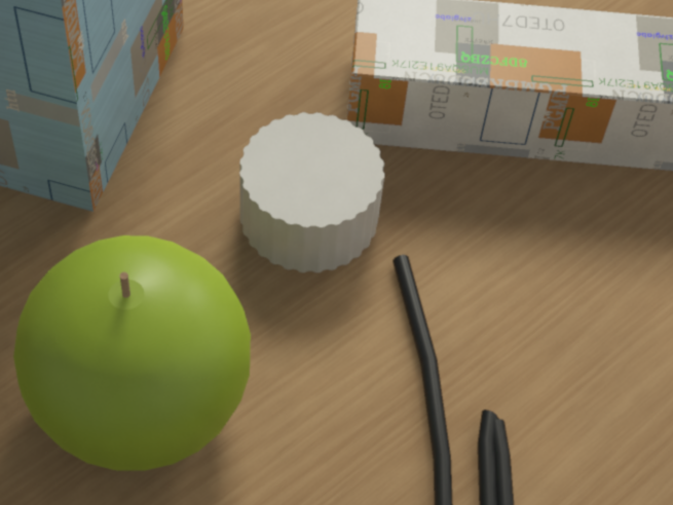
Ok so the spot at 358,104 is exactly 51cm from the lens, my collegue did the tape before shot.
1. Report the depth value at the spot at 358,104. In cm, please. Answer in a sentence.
That's 51cm.
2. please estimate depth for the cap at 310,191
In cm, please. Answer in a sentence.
The depth is 47.9cm.
